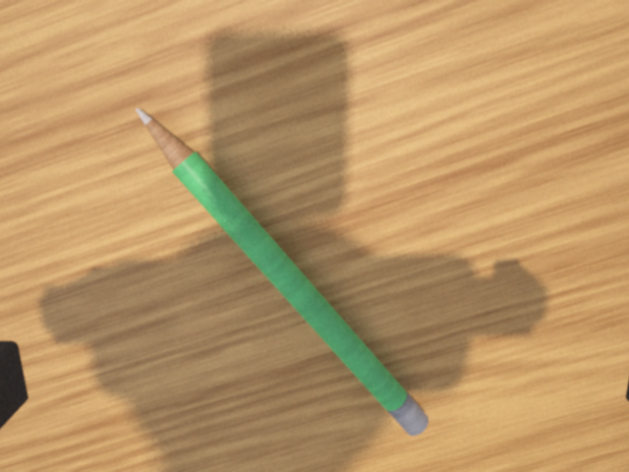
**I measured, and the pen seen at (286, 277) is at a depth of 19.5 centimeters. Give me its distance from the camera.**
19.5 centimeters

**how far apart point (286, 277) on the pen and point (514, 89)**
11 centimeters

